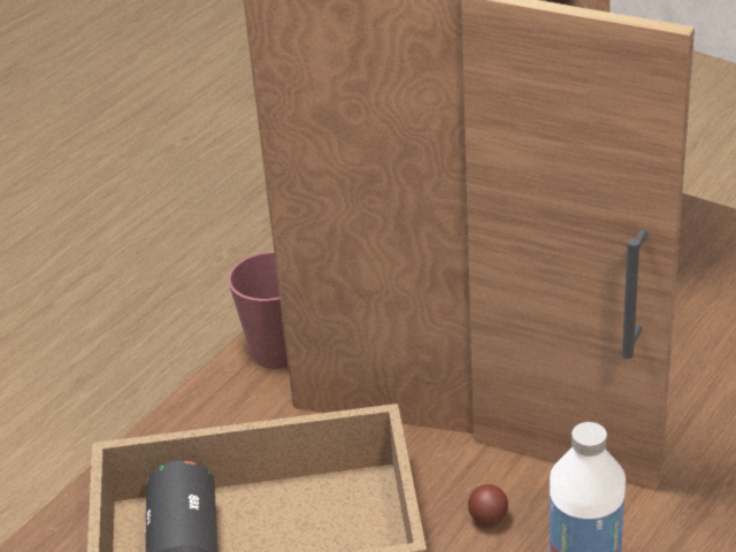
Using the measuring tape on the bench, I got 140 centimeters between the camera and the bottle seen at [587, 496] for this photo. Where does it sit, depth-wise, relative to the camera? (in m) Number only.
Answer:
1.4
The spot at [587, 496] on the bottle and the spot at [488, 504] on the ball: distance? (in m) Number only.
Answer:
0.16
